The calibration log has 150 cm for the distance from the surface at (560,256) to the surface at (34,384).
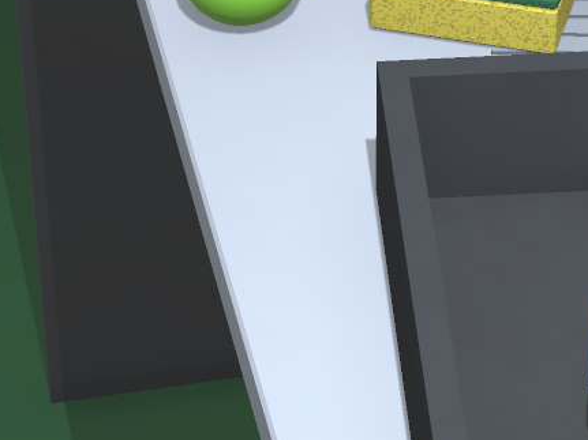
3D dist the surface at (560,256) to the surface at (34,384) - 150 cm
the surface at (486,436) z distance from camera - 136 cm
